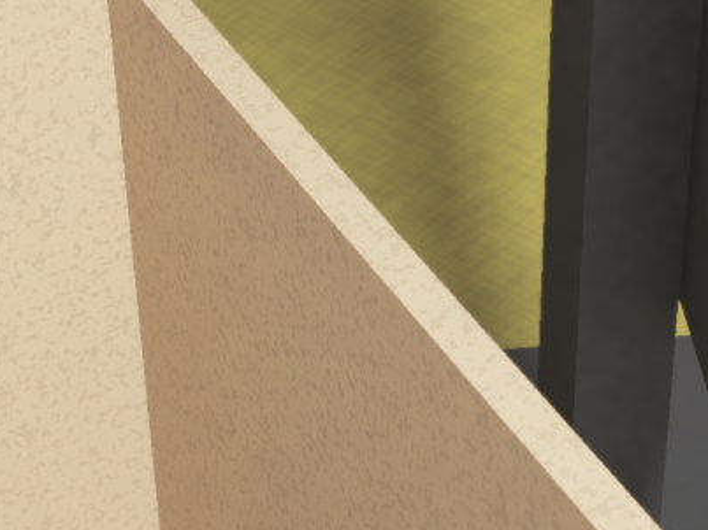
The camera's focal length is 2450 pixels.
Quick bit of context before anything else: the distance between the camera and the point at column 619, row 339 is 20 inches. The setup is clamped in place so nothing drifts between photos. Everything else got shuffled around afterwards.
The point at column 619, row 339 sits 20 inches from the camera.
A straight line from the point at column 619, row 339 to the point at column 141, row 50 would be 5 inches long.
